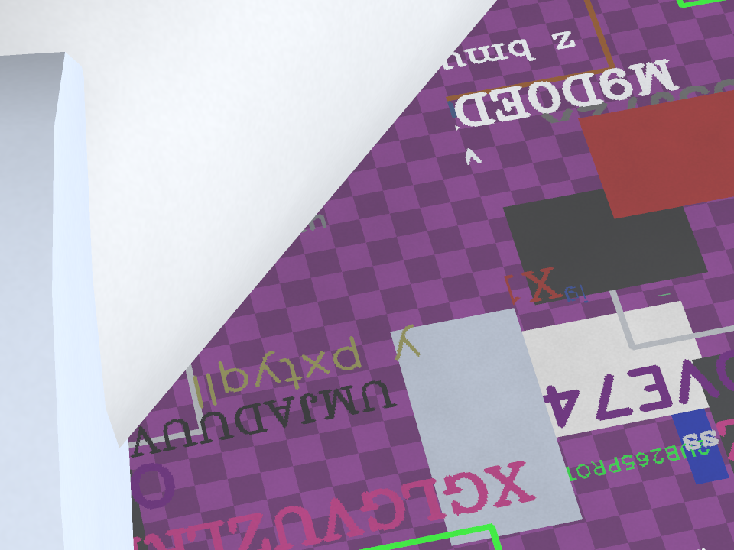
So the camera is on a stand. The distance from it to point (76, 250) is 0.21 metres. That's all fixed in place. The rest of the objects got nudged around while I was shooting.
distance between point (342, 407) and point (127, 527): 0.37 metres
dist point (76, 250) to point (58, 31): 0.03 metres
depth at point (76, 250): 0.21 metres
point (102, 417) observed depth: 0.22 metres
